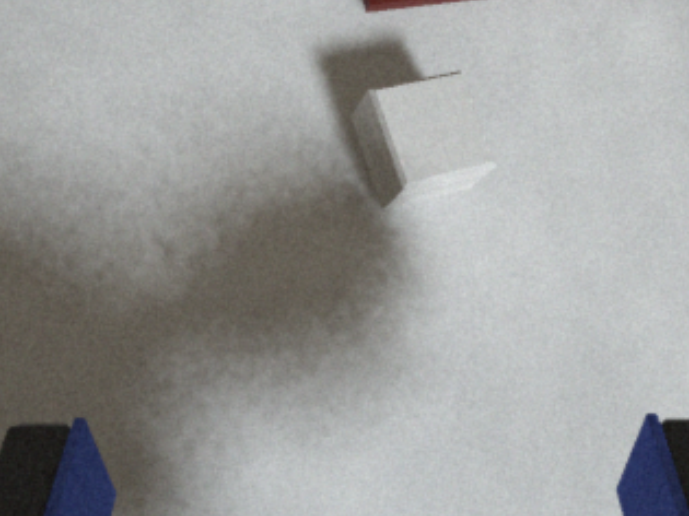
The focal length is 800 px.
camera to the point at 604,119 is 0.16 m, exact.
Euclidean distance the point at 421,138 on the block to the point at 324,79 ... 0.024 m
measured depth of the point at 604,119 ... 0.16 m
